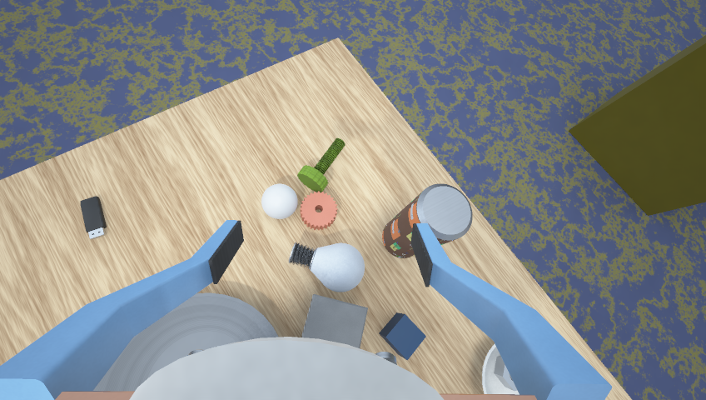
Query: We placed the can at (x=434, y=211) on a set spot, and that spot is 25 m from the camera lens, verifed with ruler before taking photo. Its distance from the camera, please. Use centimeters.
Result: About 25.3 cm, going by the photo. Is 25 m a typo?
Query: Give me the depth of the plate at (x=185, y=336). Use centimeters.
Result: 30.6 cm.
